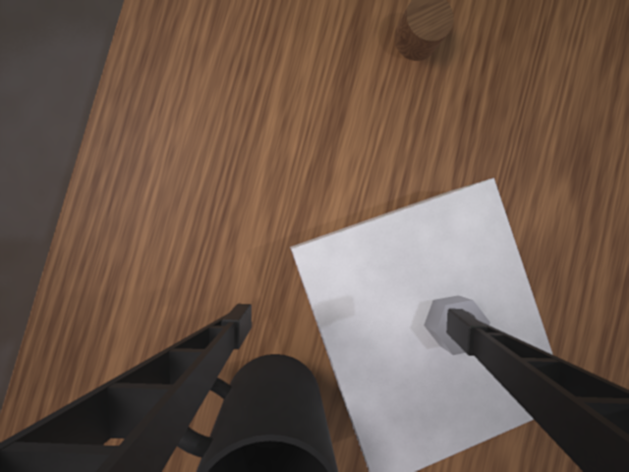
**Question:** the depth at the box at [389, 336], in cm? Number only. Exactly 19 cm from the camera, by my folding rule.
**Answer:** 19

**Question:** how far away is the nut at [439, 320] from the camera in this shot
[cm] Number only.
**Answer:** 17.7

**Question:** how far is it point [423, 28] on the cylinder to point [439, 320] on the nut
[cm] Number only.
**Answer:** 20.4

